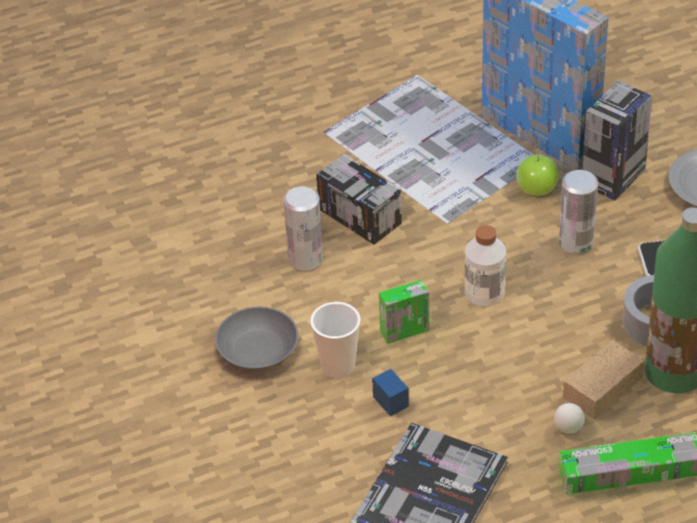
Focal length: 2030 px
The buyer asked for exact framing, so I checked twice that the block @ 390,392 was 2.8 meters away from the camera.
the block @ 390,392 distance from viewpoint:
2.8 meters
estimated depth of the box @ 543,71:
3.1 meters
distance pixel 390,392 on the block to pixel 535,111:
0.6 meters
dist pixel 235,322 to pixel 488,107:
0.6 meters
